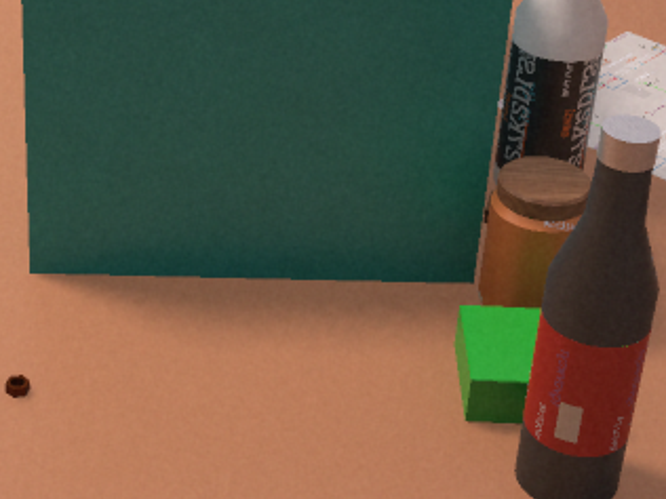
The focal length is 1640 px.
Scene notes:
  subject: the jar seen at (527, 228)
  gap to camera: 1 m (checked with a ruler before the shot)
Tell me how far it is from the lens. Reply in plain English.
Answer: 1 m.
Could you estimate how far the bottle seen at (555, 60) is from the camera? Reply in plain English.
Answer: The depth is 1.114 m.
